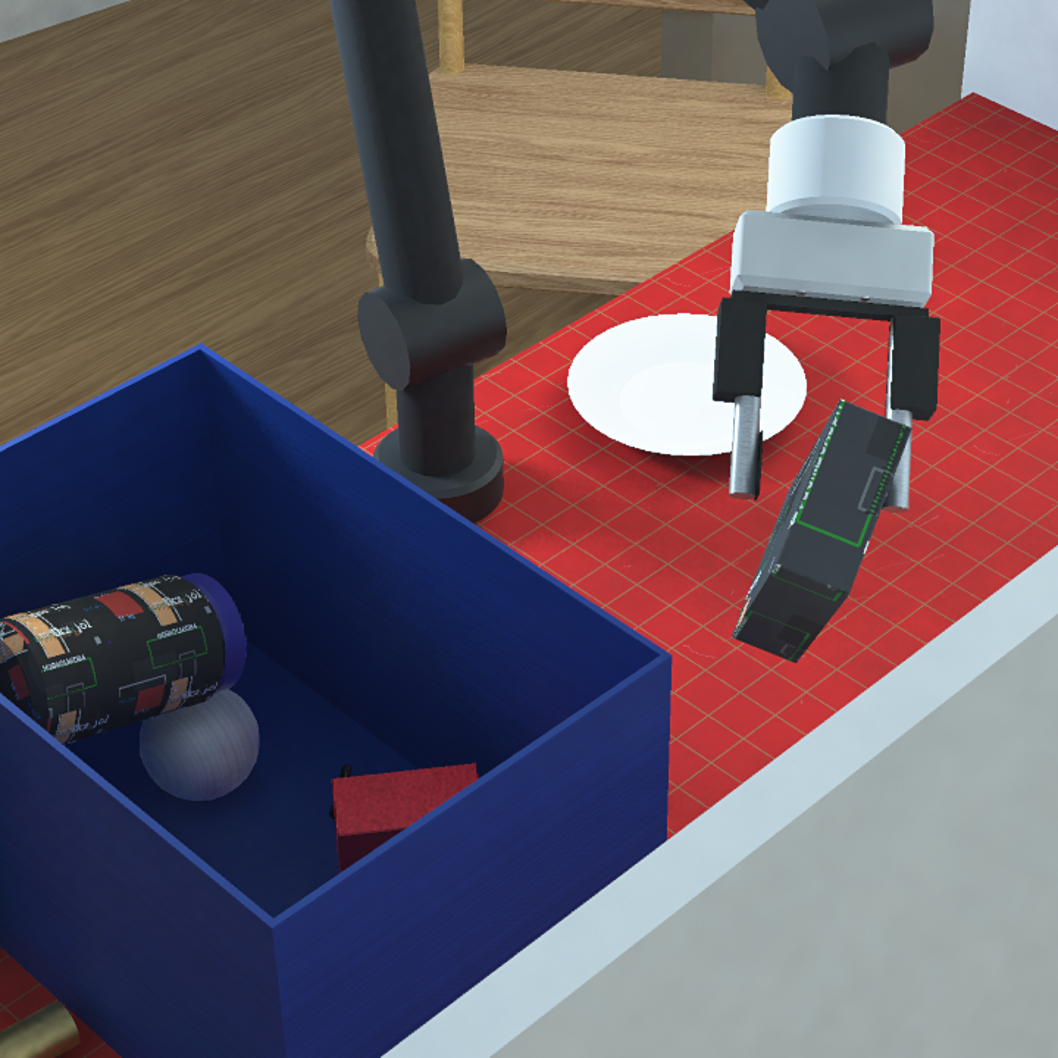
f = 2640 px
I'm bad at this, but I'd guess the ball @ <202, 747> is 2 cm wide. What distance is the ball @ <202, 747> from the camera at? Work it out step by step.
True size ≈ 6.7 cm
Edge pixels: (147, 772), (258, 729)
Size in pixels = sqrt((258 - 147)^2 + (772 - 729)^2) = 119 px
Distance from the camera = focal length * true size / size in pixels = 2640 * 6.7 / 119 = 148.6 cm
